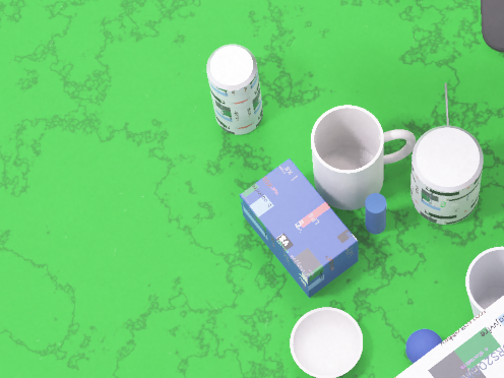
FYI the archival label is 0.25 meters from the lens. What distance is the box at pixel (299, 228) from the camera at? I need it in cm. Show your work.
Physical size: about 7.5 cm
Opposite edges: (271, 249), (328, 204)
Size in pixels = sqrt((328 - 271)^2 + (249 - 204)^2) = 73 px
Focal length: about 2000 px
Distance from the camera = focal length * physical size / size in pixels = 2000 * 7.5 / 73 = 205.5 cm
